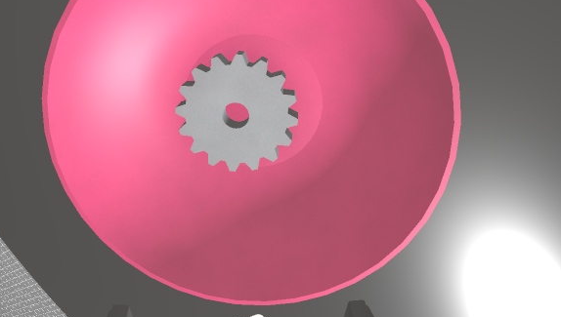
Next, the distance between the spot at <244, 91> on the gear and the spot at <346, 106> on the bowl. 2 inches.
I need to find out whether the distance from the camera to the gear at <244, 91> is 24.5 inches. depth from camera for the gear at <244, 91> 7.3 inches.
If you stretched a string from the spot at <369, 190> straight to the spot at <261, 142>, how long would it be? 2.3 inches.
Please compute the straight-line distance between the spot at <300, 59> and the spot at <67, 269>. 8.9 inches.
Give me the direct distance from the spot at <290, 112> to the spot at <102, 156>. 3.8 inches.
